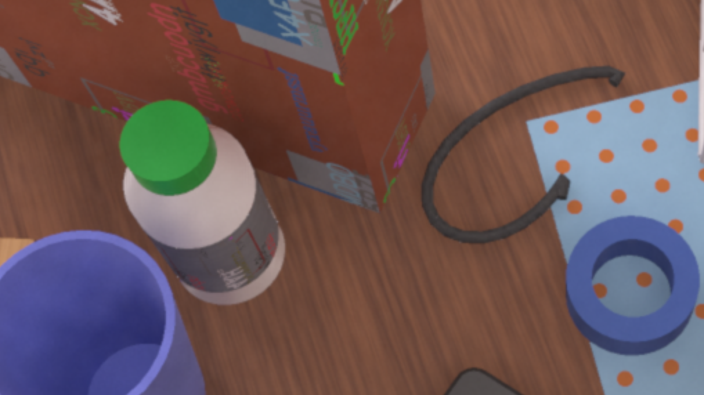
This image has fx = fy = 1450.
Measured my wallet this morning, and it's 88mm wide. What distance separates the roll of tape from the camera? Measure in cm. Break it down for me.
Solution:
Real size ≈ 5.1 cm
Edge pixels: (566, 285), (699, 285)
Apparent size = 699 - 566 = 133 px
Distance from the camera = focal length × real size / apparent size = 1450 × 5.1 / 133 = 55.6 cm
